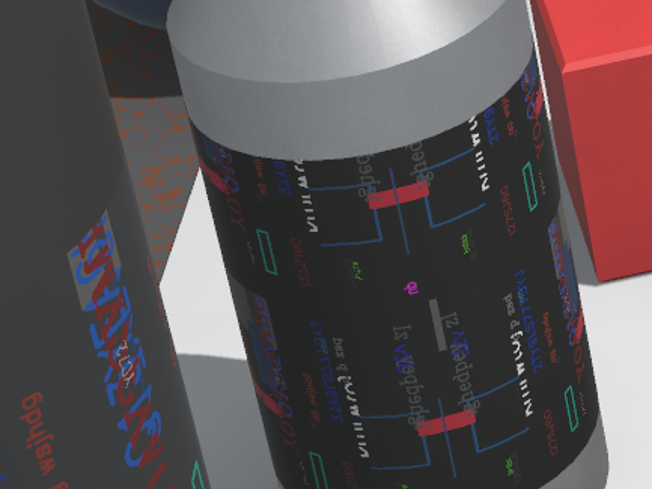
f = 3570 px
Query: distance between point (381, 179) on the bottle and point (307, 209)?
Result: 1.6 cm
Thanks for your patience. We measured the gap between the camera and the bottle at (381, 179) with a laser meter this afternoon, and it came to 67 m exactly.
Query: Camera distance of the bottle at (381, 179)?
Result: That 67 m doesn't fit this picture. I'd estimate 66.8 cm.
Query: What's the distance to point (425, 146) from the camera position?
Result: 66.6 cm
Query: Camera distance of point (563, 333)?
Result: 70.8 cm
